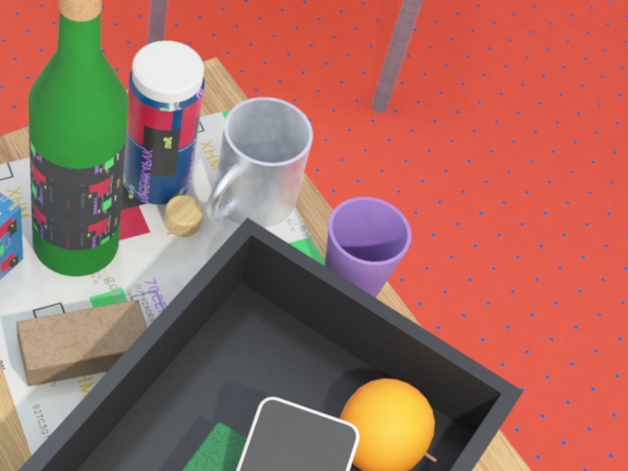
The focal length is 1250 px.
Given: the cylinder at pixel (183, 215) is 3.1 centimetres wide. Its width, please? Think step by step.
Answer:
Physical size ≈ 3.1 cm (given)
There's nothing to calculate: the width is 3.1 cm.
